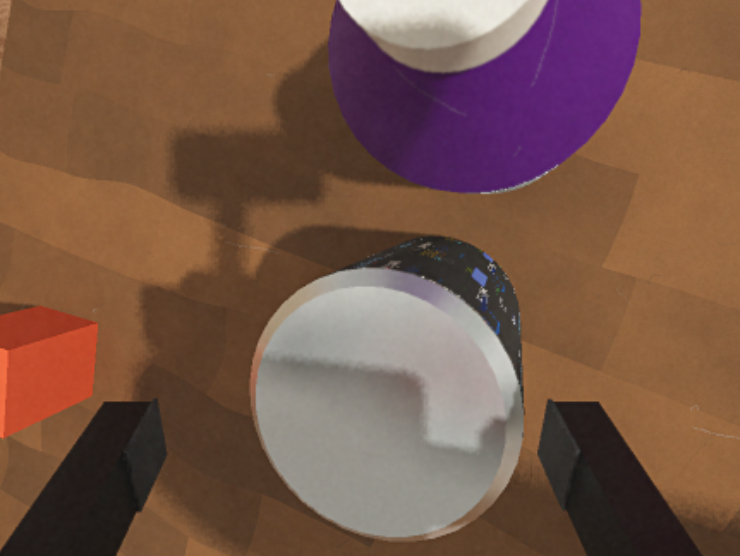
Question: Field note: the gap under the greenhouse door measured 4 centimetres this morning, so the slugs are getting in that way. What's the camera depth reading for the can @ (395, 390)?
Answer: 12.6 centimetres.

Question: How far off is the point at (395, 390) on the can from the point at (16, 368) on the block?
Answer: 21.6 centimetres.

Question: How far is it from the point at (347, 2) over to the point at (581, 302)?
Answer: 18.4 centimetres.

